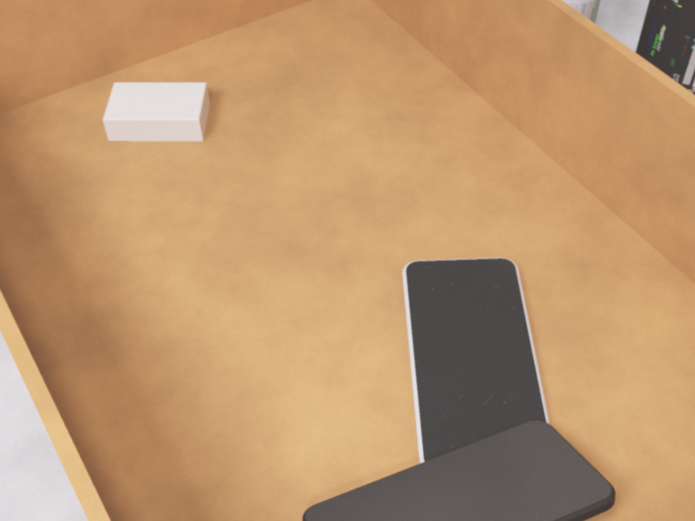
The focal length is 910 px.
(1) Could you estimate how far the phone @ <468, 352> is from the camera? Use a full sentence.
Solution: The z-distance from the camera to the phone @ <468, 352> is 54.8 centimetres.
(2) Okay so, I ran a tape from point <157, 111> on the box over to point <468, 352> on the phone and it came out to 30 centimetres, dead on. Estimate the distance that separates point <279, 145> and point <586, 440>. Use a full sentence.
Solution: A string stretched from point <279, 145> to point <586, 440> would measure 31.3 centimetres.
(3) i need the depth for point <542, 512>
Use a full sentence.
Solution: The range from the camera to point <542, 512> is 44.5 centimetres.
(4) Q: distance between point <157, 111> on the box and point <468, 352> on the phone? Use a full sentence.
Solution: The vector from point <157, 111> on the box to point <468, 352> on the phone has a length of 30 centimetres.
